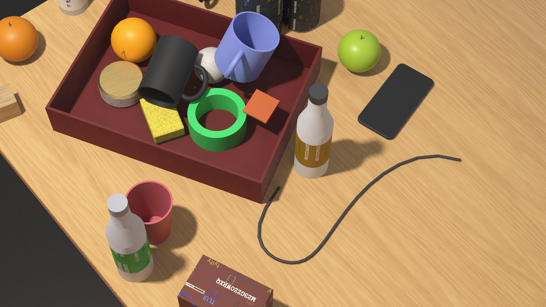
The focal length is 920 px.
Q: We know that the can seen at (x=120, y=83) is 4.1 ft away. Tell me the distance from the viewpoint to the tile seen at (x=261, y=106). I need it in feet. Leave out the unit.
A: 4
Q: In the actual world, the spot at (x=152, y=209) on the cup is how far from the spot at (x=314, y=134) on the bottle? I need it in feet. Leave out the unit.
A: 0.8
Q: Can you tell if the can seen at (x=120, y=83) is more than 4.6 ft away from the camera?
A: no
